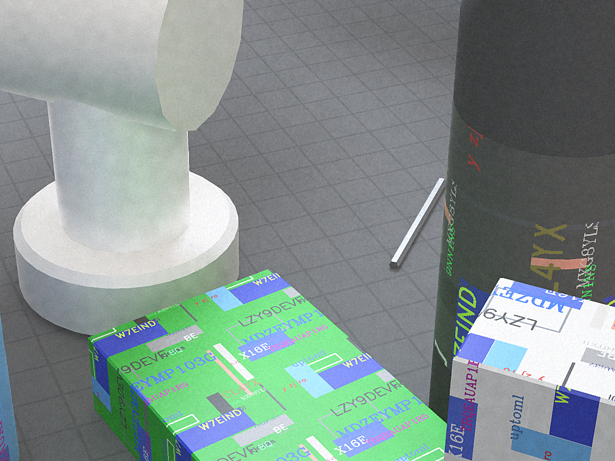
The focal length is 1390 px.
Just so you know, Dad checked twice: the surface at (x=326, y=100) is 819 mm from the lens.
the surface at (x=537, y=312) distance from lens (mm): 359
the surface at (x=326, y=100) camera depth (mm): 819
